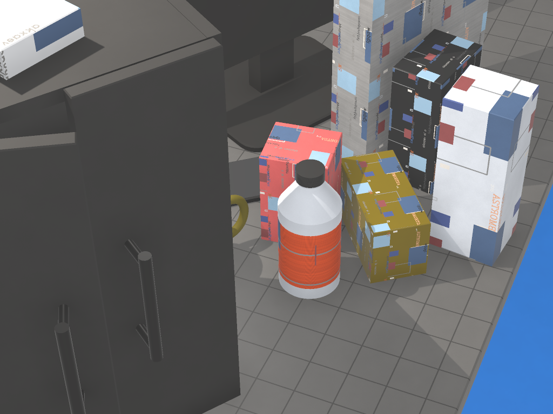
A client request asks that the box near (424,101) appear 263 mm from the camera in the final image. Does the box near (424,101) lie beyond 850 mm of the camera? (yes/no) Yes
